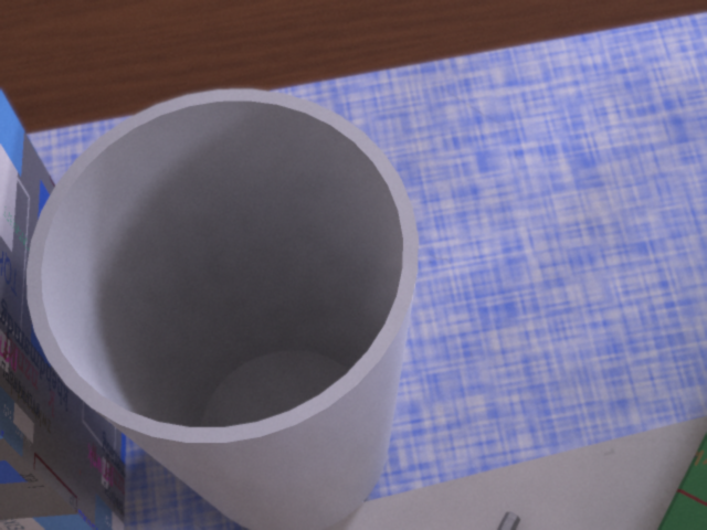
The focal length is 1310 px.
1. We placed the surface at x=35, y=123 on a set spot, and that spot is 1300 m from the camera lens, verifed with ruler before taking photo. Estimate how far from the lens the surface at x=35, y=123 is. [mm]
1300 m can't be right. It looks like about 1307 mm.
